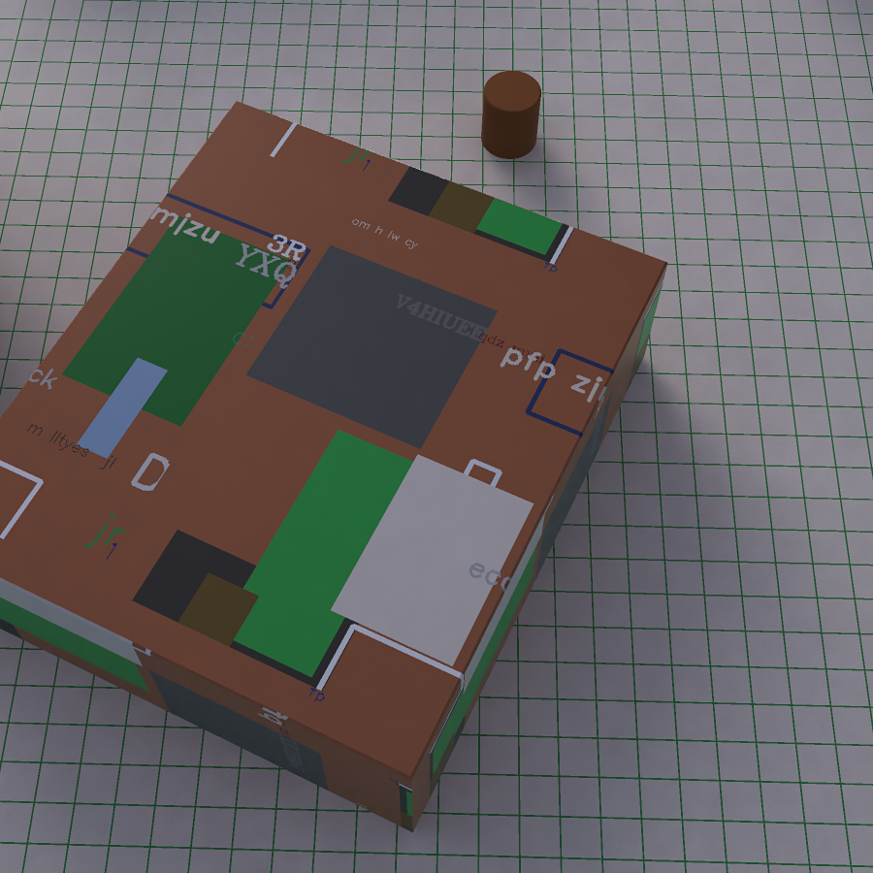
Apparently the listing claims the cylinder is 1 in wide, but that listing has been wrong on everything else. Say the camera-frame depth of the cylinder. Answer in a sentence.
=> Seen from the camera, the cylinder lies at a depth of 21.3 in.
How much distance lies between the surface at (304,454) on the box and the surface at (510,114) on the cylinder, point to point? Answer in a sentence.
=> Taking depth into account, the surface at (304,454) on the box and the surface at (510,114) on the cylinder are 7.5 in apart.
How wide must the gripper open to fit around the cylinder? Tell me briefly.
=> The width across the cylinder works out to 0.9 in.
